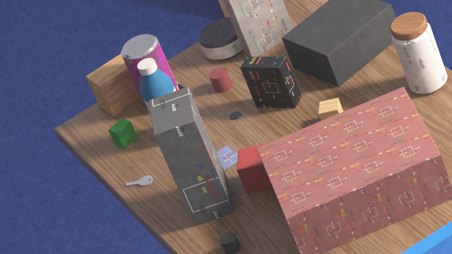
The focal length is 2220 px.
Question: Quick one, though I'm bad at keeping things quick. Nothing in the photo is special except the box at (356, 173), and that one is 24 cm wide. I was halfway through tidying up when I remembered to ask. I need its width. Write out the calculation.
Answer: True size ~ 24.0 cm (from the question)
There's nothing to calculate: the width is 24.0 cm.
